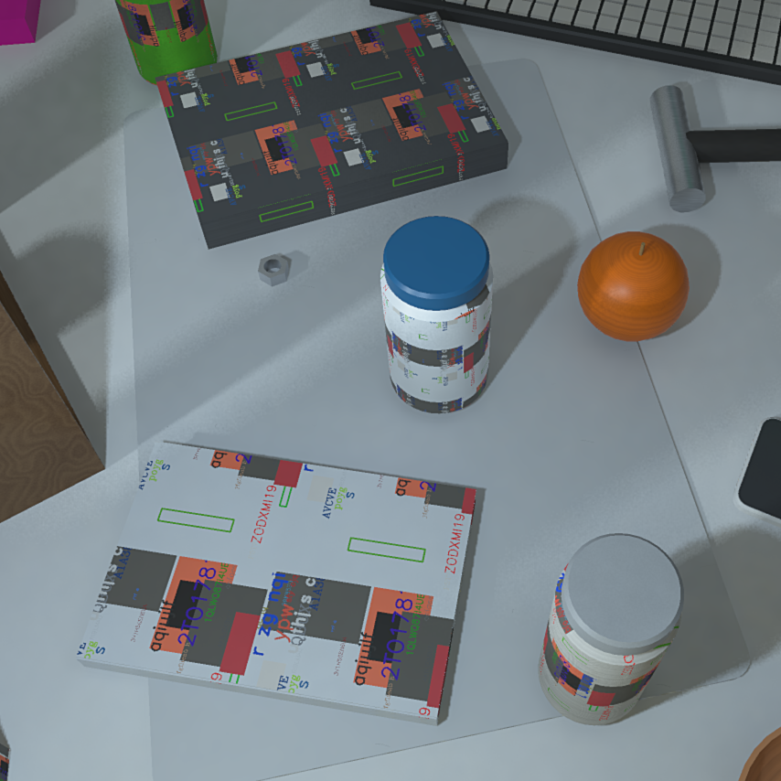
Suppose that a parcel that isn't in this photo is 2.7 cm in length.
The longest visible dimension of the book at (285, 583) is 21 cm.
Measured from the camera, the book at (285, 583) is 59 cm away.
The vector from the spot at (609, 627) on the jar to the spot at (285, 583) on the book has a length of 22 cm.
